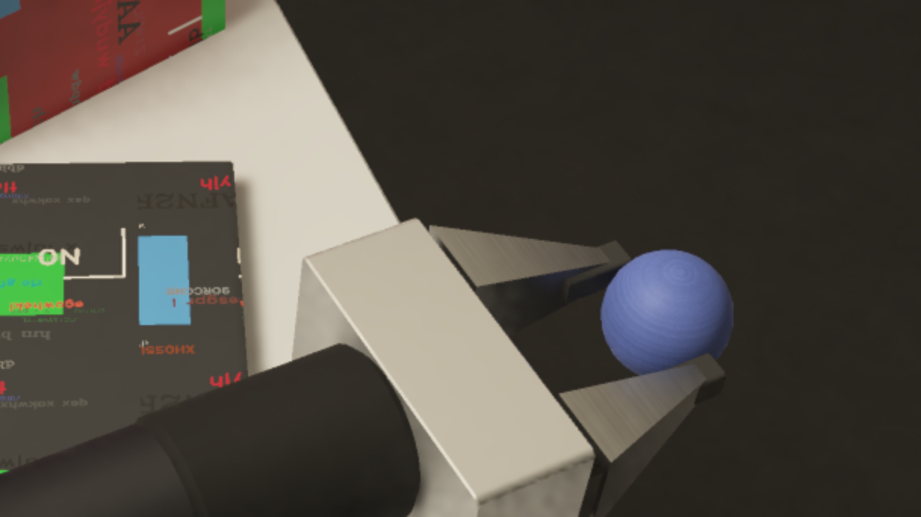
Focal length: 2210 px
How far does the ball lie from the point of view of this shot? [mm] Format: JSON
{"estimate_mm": 652}
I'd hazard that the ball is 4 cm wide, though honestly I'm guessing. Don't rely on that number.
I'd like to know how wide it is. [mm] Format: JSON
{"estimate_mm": 38}
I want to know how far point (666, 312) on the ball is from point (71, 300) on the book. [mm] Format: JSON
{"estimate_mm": 331}
